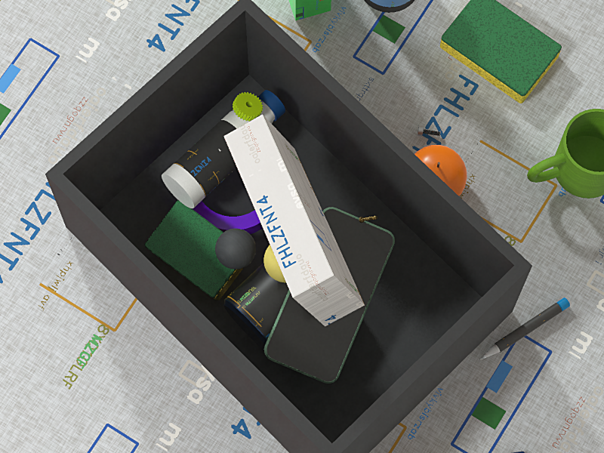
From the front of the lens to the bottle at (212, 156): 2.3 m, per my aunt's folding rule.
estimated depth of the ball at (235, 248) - 2.27 m.
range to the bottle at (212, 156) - 2.3 m.
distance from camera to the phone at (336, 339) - 2.26 m.
